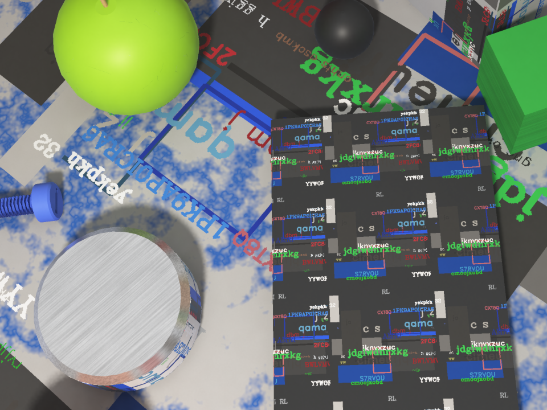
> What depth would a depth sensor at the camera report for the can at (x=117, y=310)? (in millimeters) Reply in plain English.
The distance from the camera to the can at (x=117, y=310) is 415 mm.
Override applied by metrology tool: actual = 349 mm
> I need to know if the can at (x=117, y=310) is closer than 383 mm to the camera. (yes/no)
Yes
